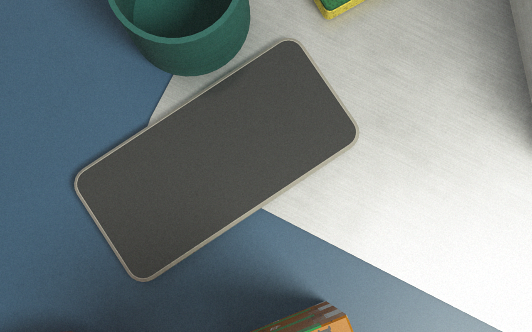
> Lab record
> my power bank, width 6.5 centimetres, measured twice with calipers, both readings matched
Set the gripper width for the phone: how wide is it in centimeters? 7.4 centimetres
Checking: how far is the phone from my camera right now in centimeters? 54.1 centimetres
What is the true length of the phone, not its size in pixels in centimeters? 15.3 centimetres
